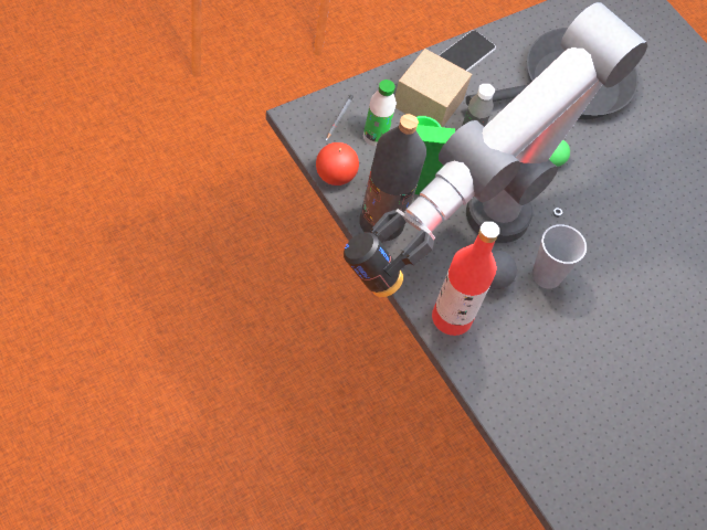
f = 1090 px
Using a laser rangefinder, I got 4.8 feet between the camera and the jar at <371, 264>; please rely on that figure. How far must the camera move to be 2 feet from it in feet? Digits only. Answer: 2.8
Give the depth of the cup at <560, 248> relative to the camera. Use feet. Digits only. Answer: 5.5
